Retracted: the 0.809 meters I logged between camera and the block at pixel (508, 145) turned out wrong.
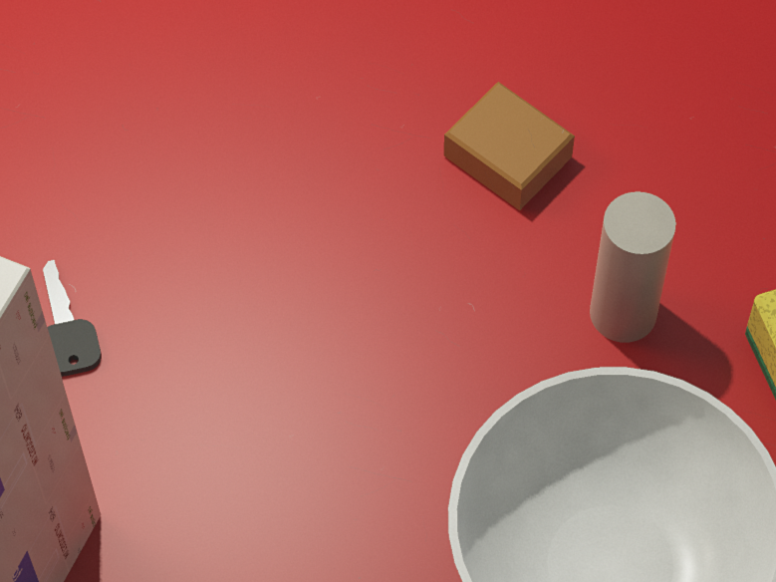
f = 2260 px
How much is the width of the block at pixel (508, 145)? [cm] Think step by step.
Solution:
Distance from the camera ≈ 91.0 cm
Edges: (465, 114), (552, 177)
Size in the image = √((552 - 465)² + (177 - 114)²) = 107 px
True size = distance from the camera × size in the image / focal length = 91.0 × 107 / 2260 = 4.3 cm
